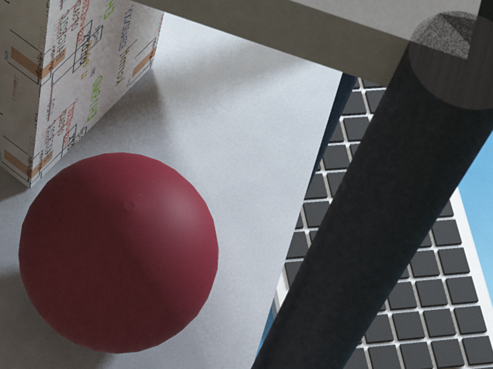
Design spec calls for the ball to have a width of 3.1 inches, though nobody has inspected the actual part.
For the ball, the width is 2.5 inches.
